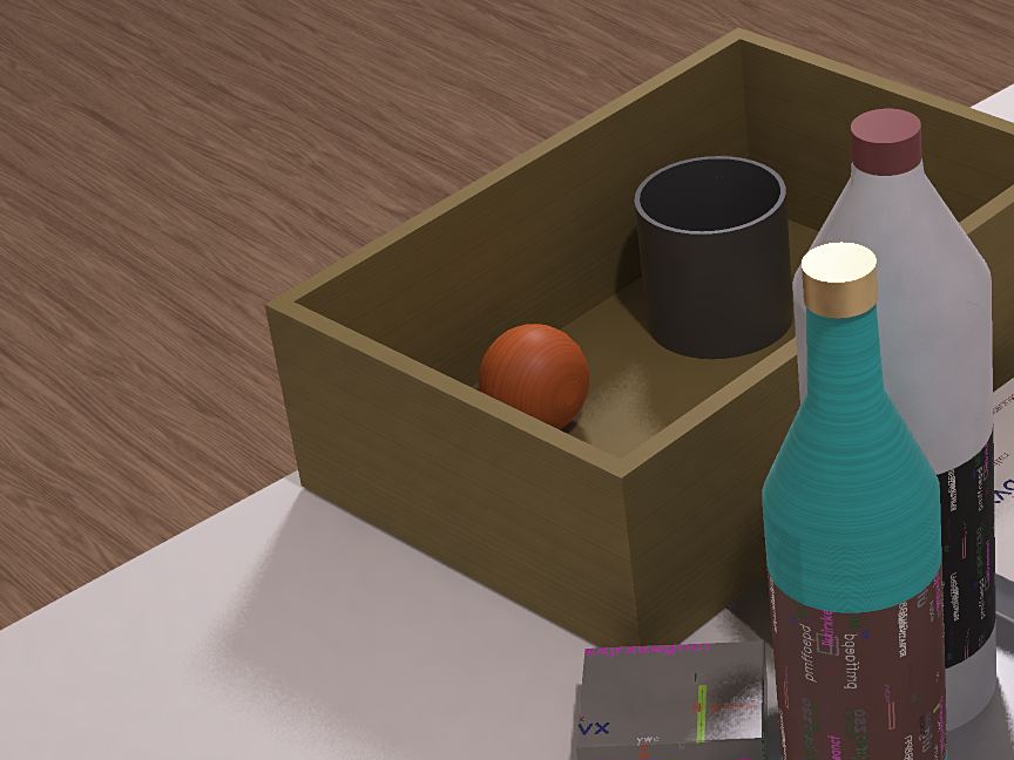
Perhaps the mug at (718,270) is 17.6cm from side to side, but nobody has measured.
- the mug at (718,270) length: 12.2cm.
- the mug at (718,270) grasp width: 8.5cm.
